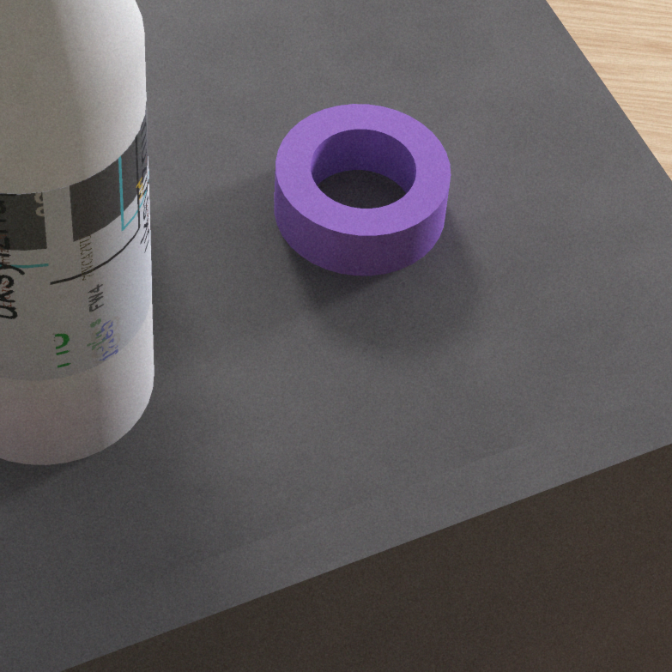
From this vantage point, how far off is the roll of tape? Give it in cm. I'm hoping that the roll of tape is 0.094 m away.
63.8 cm
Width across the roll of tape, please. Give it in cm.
5.2 cm
